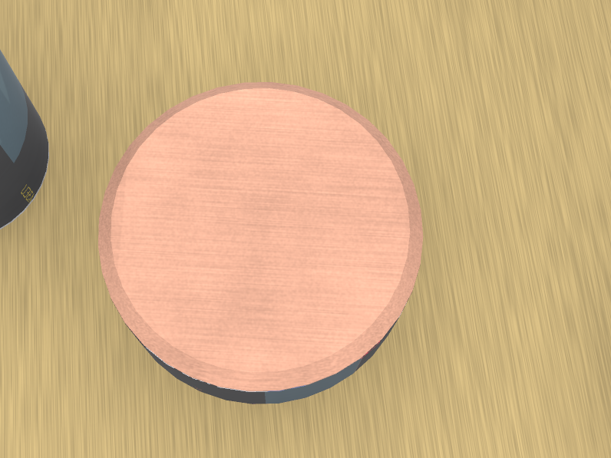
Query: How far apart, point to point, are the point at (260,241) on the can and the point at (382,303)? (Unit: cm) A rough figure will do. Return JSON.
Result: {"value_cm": 3}
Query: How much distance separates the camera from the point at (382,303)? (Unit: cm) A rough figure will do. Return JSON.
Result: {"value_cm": 22}
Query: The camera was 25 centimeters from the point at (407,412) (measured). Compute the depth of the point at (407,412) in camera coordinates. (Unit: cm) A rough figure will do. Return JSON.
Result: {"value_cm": 25}
